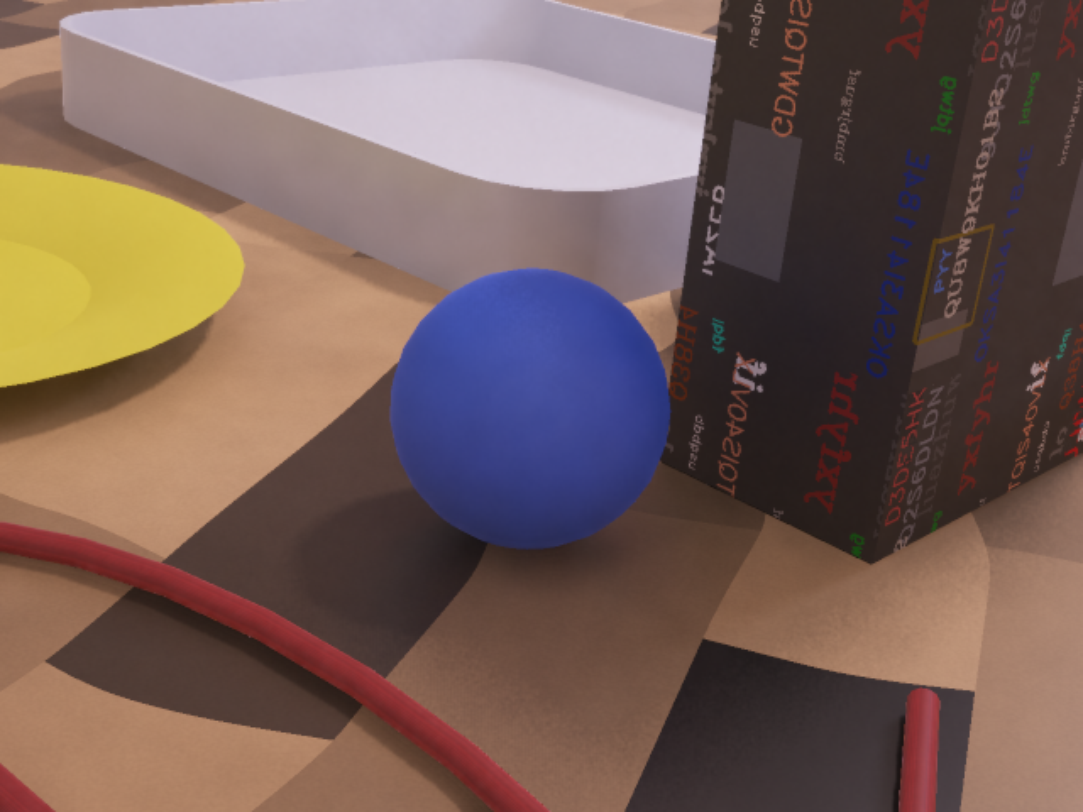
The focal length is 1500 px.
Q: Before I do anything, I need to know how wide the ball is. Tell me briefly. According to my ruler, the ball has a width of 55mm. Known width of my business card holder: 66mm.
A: 55mm wide.
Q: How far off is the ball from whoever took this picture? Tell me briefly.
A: That's 279mm.
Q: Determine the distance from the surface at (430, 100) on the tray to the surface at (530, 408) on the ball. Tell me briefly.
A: It comes to 420mm.
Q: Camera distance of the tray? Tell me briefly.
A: 672mm from the camera.
